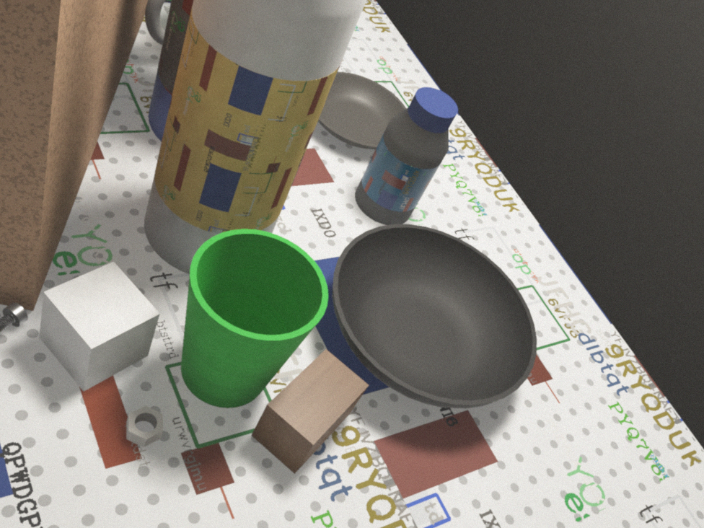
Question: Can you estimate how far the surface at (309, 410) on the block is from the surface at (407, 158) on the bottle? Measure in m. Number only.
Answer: 0.192

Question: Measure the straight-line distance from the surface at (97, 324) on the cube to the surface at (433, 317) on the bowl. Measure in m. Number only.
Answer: 0.215

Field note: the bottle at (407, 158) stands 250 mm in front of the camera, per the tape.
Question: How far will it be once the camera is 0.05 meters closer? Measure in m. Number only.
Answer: 0.2

